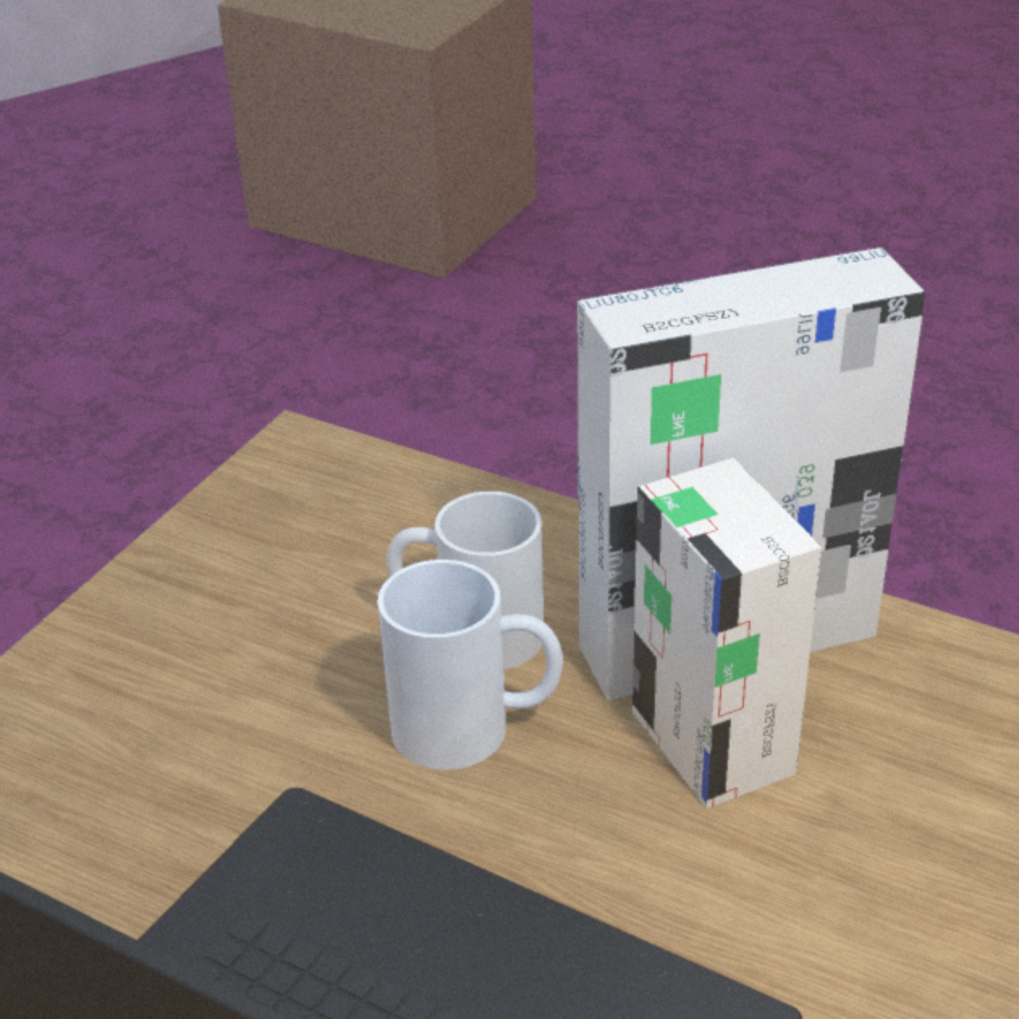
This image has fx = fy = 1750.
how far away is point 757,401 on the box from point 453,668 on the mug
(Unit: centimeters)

Straight line: 23.7cm.

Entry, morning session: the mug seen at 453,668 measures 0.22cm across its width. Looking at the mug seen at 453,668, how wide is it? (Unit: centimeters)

It looks closer to 10.6cm, so I'd double-check that 0.22cm.

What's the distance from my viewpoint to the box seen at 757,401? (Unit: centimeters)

101.9cm.

